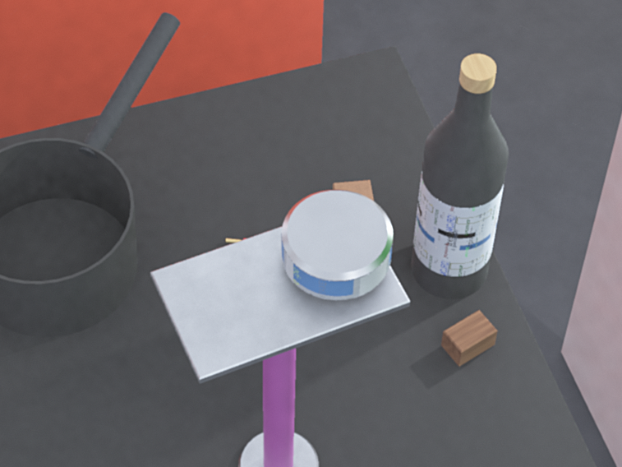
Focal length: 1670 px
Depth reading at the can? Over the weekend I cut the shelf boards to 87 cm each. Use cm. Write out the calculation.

Real size ~ 8.3 cm
Endpoints: (282, 245), (391, 245)
Size in the image = 391 - 282 = 109 px
Depth = focal length * real size / size in the image = 1670 * 8.3 / 109 = 127.2 cm
